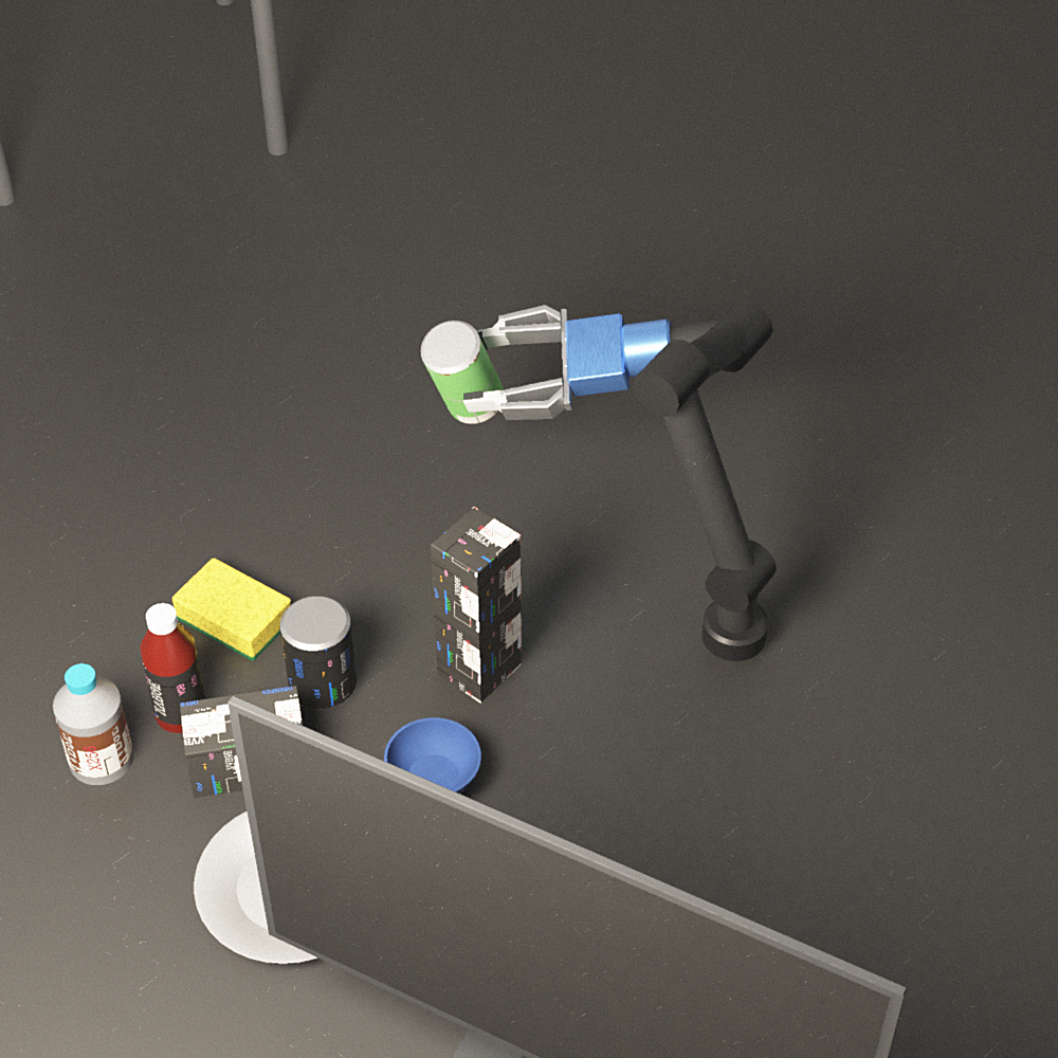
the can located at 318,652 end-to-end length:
0.12 m
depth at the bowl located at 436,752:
2.2 m
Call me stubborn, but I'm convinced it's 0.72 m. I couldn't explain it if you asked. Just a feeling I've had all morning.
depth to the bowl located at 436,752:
2.2 m
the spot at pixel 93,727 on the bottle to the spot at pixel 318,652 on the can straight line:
0.24 m
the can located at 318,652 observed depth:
2.17 m
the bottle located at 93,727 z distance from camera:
2.11 m
